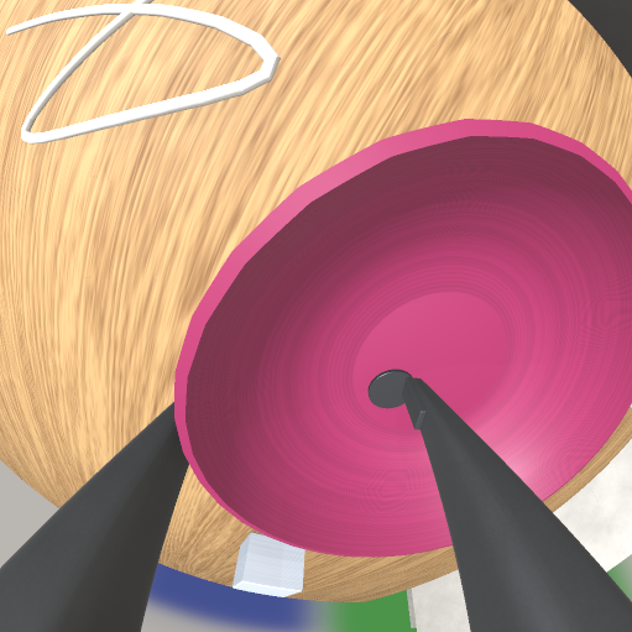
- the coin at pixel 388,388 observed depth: 11.2cm
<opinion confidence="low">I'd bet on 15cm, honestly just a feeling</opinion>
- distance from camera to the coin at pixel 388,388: 11.2cm
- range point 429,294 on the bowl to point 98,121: 14.1cm
